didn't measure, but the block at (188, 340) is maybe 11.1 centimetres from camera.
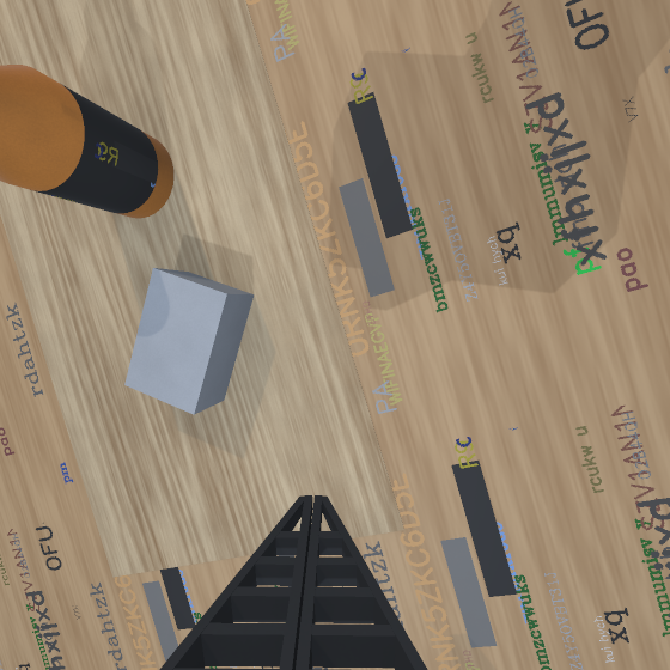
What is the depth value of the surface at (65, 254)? The surface at (65, 254) is at a depth of 27.2 centimetres.
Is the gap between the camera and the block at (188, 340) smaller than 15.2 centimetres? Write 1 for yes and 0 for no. 0
